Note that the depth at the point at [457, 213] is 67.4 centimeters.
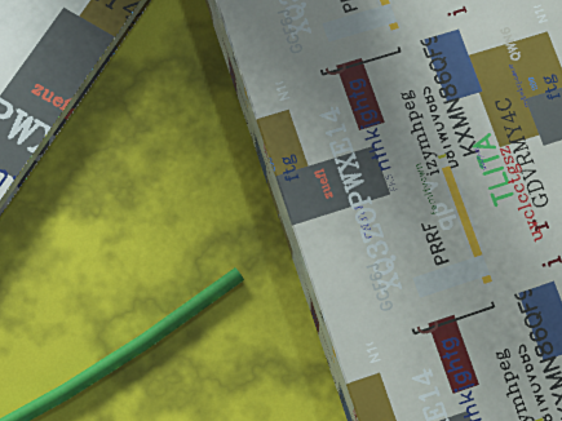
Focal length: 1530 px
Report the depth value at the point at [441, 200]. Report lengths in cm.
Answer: 67.6
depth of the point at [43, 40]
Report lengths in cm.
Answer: 74.9
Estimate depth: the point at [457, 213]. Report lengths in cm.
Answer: 67.4
